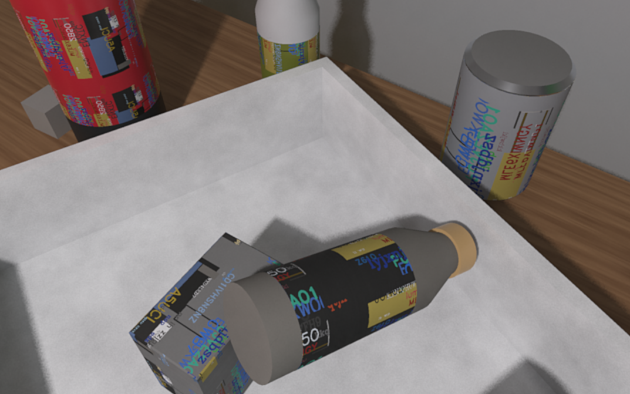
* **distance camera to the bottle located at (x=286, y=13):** 36.2 cm
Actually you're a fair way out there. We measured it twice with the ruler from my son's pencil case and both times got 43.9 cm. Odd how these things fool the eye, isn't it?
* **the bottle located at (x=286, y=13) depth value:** 43.9 cm
